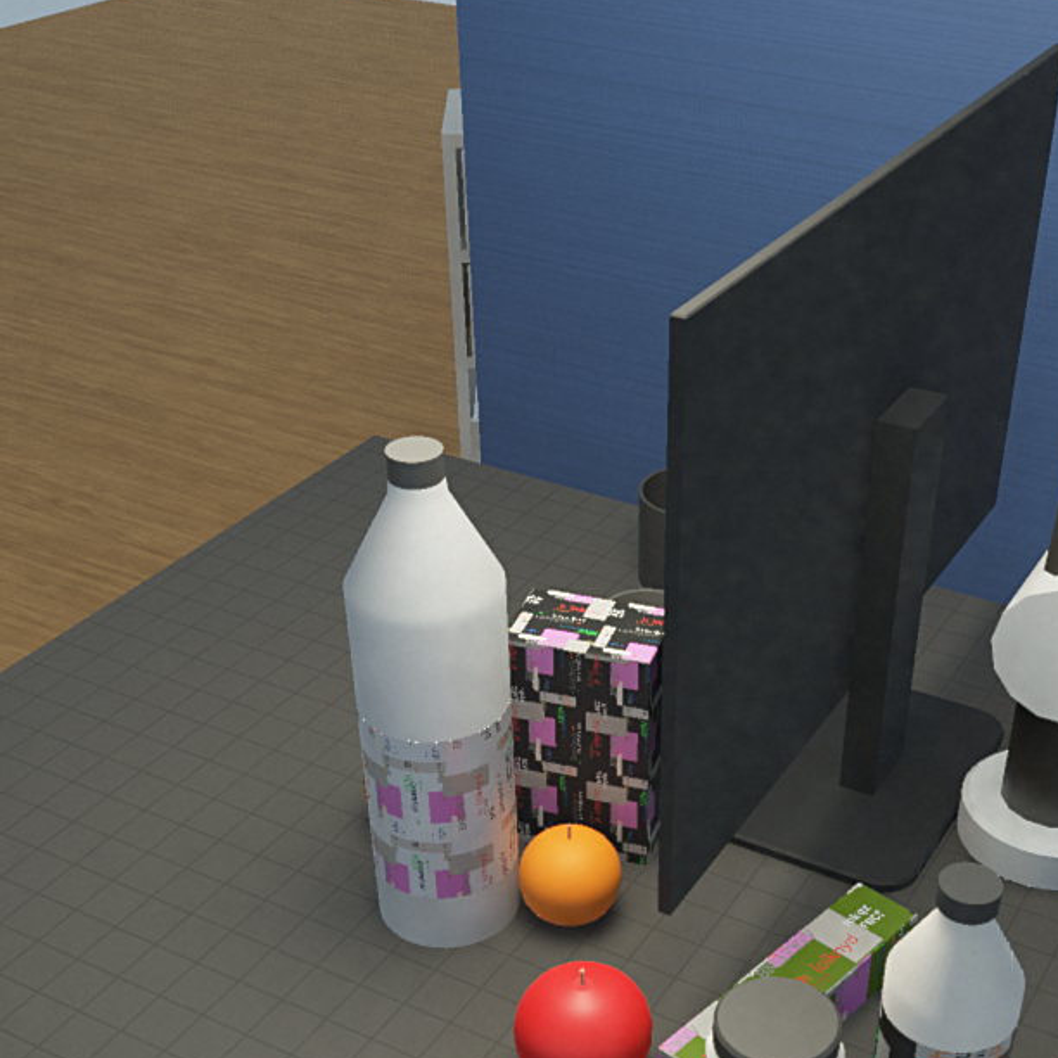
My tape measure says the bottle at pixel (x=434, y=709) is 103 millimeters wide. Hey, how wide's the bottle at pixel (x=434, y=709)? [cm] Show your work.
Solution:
Actual size: about 10.3 cm (as stated)
No estimate is needed, so the answer is 10.3 cm.
